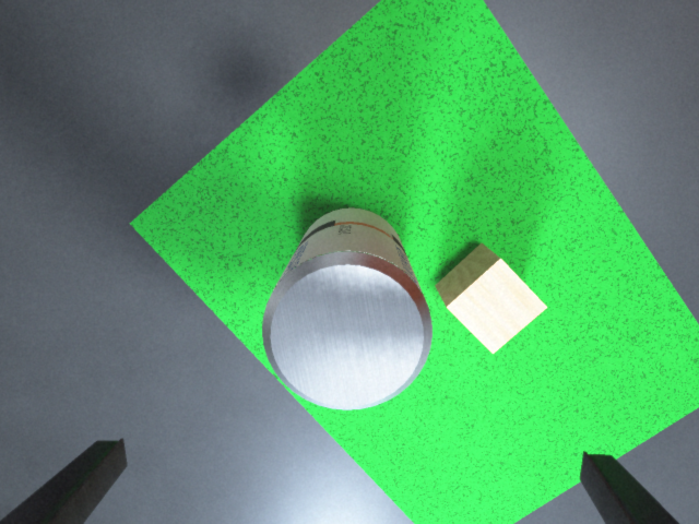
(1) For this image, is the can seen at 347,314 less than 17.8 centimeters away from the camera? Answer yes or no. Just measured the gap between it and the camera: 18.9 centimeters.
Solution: No
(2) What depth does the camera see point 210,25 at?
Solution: About 28.5 centimeters
